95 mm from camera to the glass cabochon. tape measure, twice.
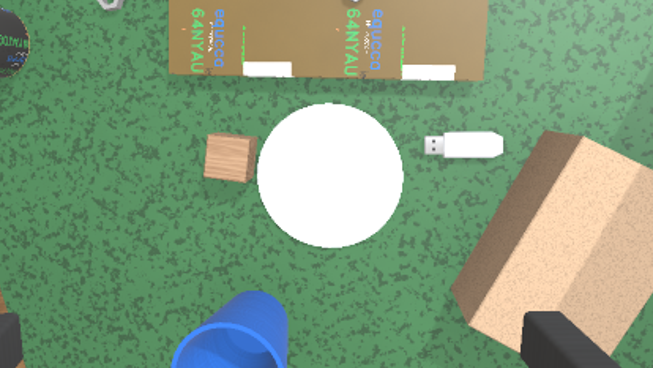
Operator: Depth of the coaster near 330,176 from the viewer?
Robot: Roughly 374 mm.
